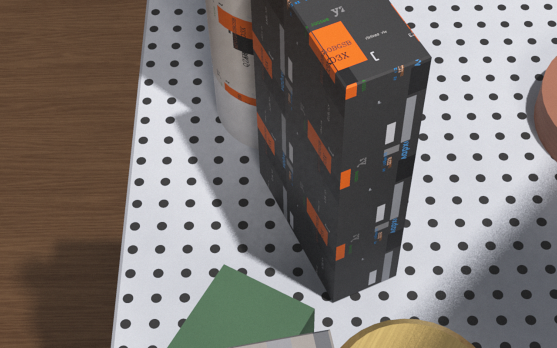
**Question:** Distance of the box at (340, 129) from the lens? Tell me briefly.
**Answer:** Somewhere near 0.402 meters.

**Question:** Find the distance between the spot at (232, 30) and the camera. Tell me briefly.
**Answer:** Somewhere near 0.503 meters.

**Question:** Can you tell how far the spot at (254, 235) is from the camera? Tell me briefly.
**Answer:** Its depth is about 0.544 meters.

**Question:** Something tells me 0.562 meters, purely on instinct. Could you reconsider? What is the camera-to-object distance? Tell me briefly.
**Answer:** Depth: 0.544 meters.

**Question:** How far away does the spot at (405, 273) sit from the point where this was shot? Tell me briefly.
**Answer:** Close to 0.528 meters.

